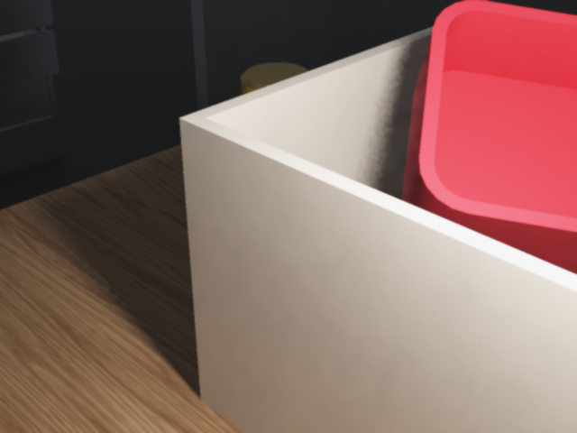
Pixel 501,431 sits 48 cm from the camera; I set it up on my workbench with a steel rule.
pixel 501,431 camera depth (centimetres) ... 48
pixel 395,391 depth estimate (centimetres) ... 53
